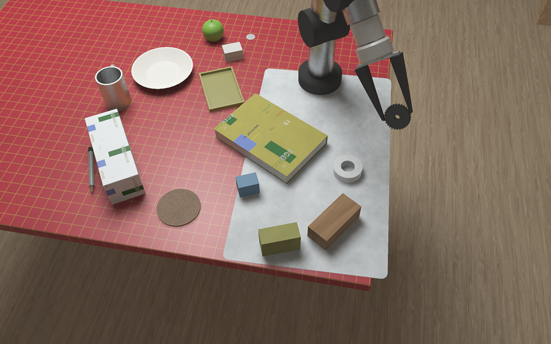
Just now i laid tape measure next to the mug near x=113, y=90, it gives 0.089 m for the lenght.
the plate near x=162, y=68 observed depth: 1.121 m.
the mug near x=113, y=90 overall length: 0.089 m.
